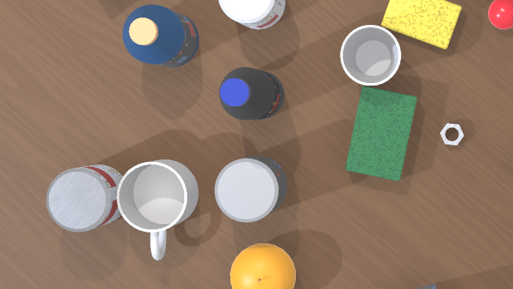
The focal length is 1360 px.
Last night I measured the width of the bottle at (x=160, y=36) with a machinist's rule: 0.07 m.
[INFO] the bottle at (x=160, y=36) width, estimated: 0.07 m
